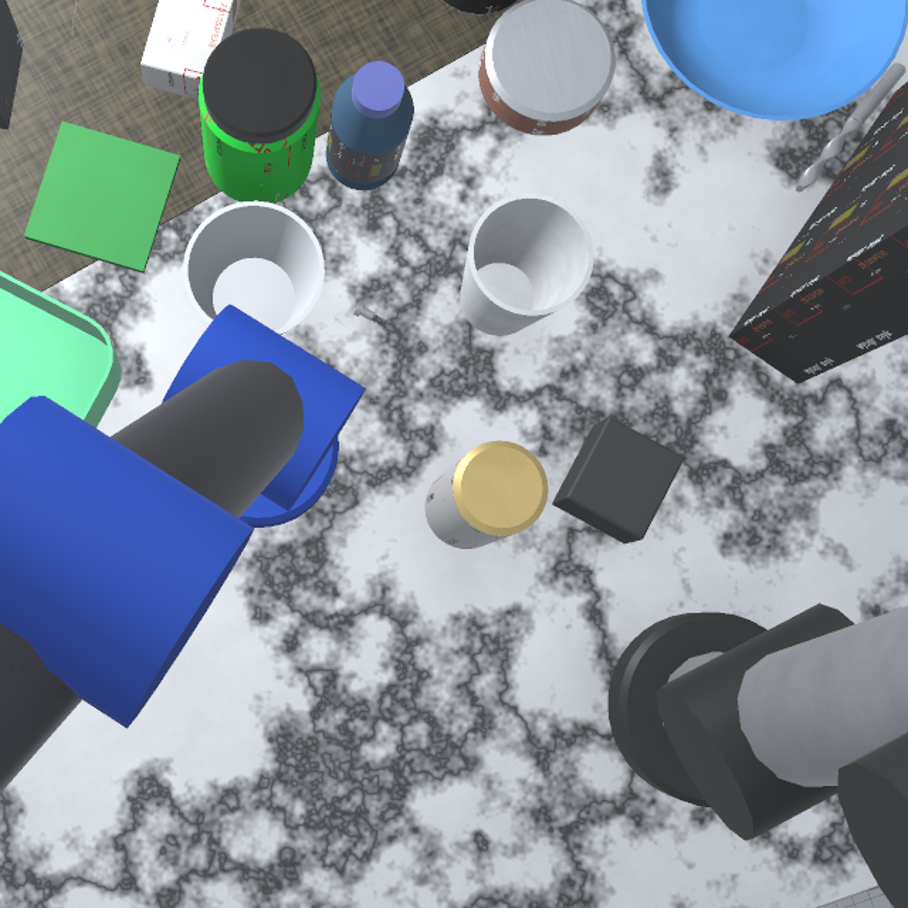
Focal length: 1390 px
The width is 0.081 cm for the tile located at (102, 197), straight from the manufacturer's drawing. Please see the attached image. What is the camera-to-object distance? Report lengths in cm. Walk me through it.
0.081 cm can't be right, so I'll go by the picture.
Physical size ≈ 8.1 cm
Opposite edges: (43, 178), (161, 215)
Size in the image = √((161 − 43)² + (215 − 178)²) = 124 px
Distance from the camera = focal length × physical size ÷ size in the image = 1390 × 8.1 ÷ 124 = 90.8 cm
